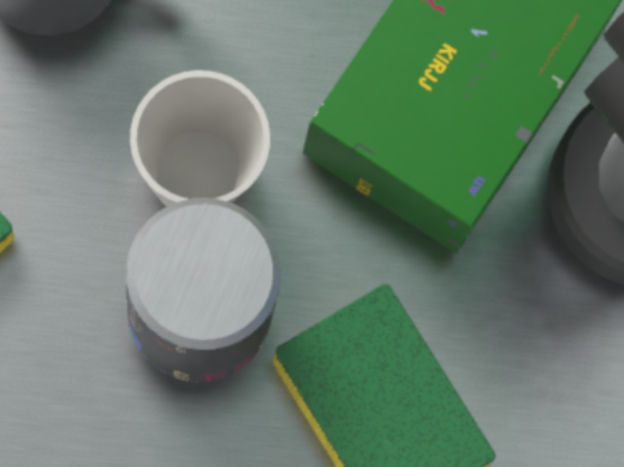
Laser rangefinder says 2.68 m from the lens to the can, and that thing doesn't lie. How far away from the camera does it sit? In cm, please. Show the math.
Depth = 268.0 cm (given)
No estimate is needed, so the answer is 268.0 cm.
